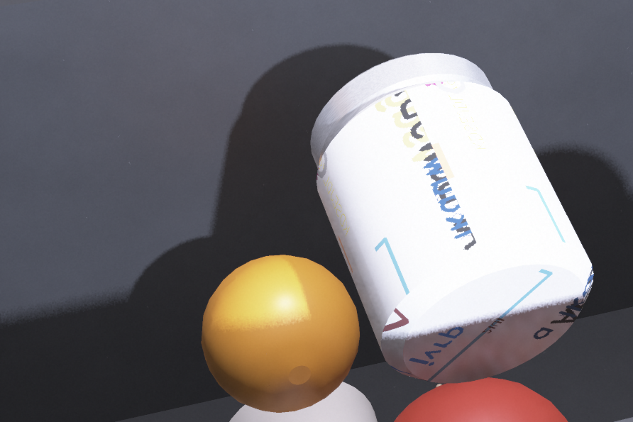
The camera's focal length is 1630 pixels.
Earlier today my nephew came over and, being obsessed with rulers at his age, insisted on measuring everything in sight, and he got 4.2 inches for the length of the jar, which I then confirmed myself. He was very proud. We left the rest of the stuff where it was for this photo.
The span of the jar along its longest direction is 4.2 inches.
